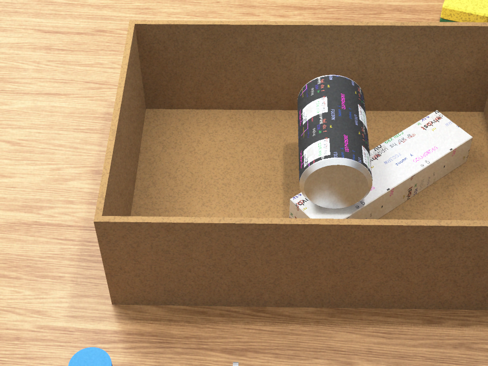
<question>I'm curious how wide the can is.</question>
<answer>6.4 cm.</answer>
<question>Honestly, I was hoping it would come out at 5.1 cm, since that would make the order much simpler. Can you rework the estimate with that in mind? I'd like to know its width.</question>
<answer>6.4 cm.</answer>
